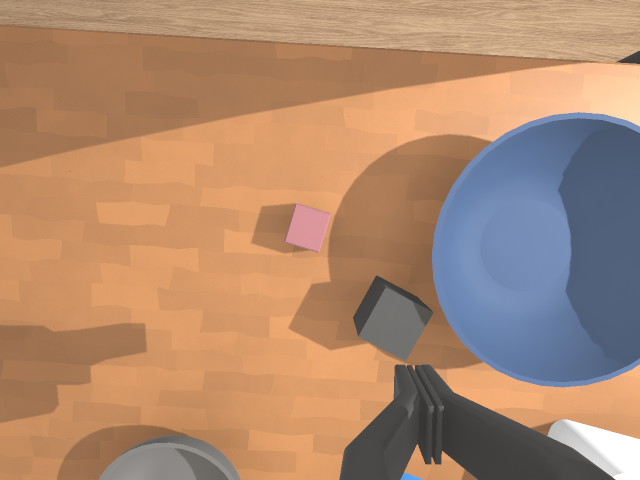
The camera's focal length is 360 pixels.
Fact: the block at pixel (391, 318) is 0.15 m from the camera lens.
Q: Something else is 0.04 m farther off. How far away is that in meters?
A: 0.19 m
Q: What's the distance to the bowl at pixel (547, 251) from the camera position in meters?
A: 0.17 m
